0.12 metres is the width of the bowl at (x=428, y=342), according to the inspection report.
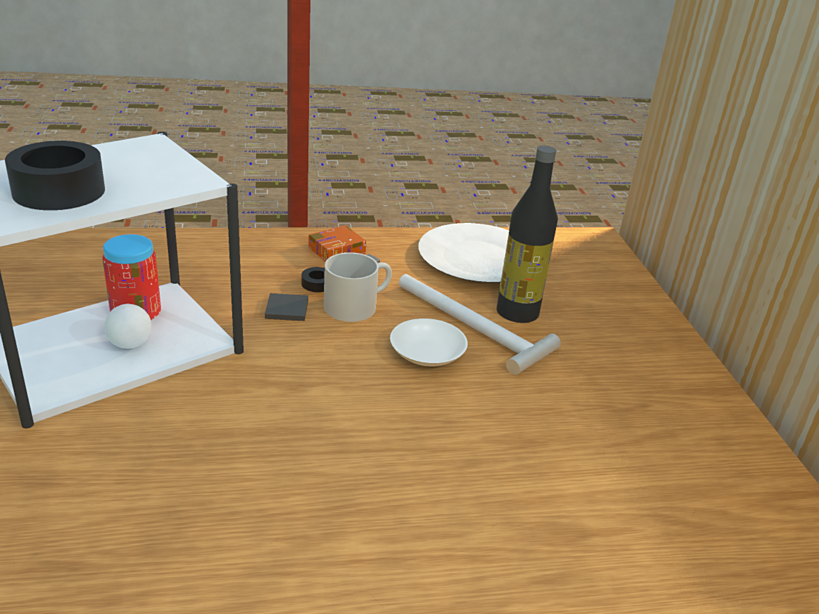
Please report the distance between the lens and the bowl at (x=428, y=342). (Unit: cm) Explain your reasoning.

Real size = 12.0 cm (given)
Edges: (391, 342), (467, 342)
Size in the image = 467 - 391 = 76 px
Focal length ≈ 810 px
Distance = focal length * real size / size in the image = 810 * 12.0 / 76 = 127.9 cm
